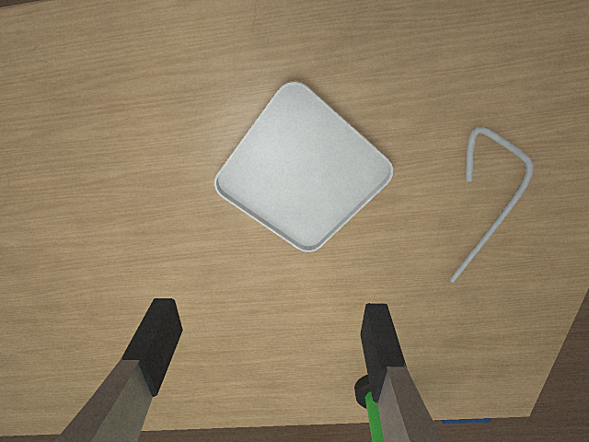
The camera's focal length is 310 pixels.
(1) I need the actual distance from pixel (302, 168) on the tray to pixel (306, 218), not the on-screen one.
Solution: 6.5 cm.
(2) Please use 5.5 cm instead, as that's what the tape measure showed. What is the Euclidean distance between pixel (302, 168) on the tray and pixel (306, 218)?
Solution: 5.5 cm.
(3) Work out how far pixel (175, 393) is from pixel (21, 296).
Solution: 26 cm.
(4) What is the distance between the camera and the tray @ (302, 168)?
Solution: 29.6 cm.
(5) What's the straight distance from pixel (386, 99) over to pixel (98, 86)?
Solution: 24.7 cm.
